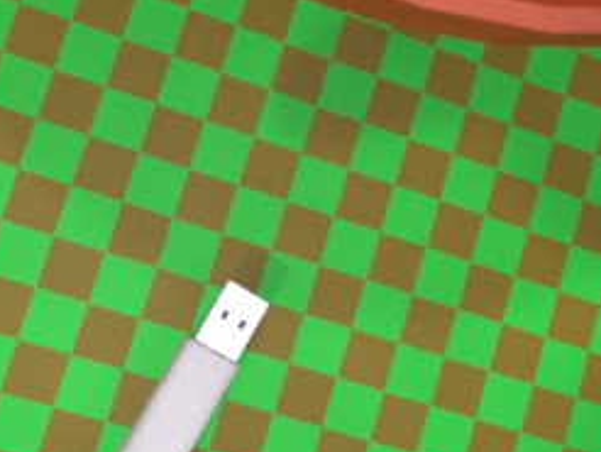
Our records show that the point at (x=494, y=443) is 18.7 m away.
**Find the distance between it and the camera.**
Roughly 18.7 centimeters. The 18.7 m figure must have the wrong number or unit.

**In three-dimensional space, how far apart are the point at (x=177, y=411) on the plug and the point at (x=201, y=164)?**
Approx. 4.5 centimeters

